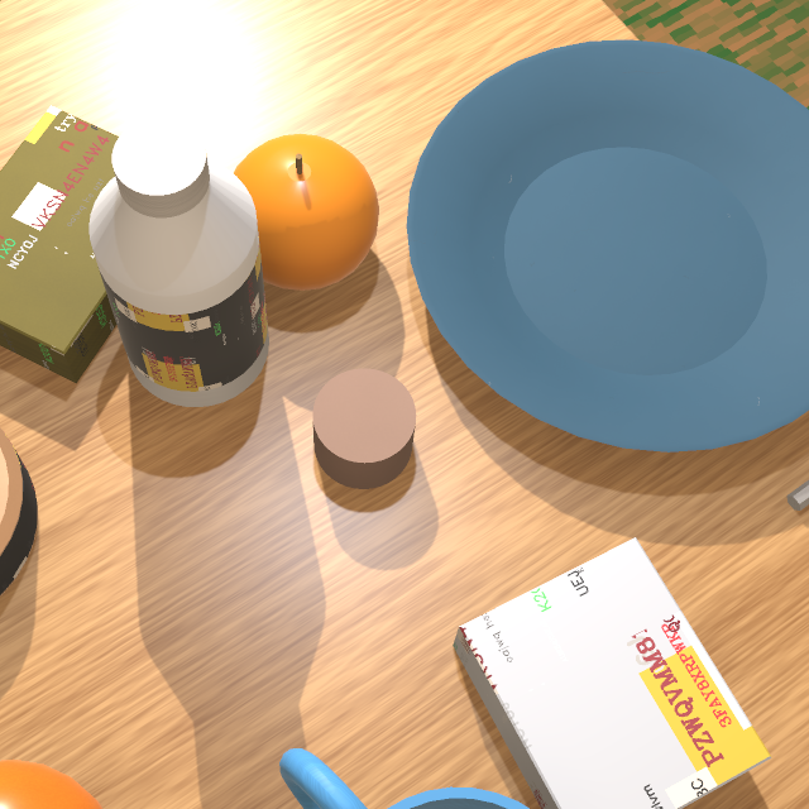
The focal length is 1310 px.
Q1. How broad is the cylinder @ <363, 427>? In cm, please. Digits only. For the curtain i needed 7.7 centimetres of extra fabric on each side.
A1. 3.8

